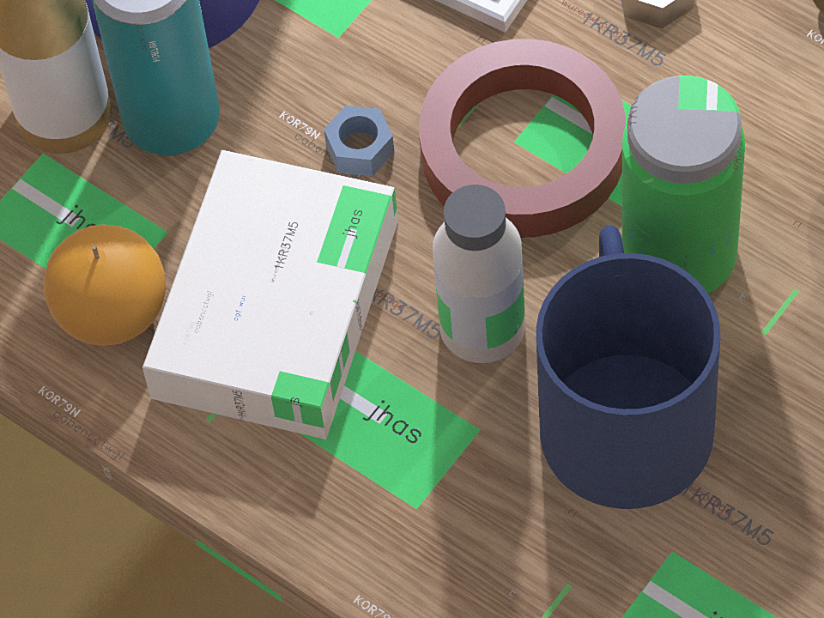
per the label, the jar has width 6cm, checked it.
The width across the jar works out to 6cm.
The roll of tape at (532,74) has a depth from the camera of 177cm.
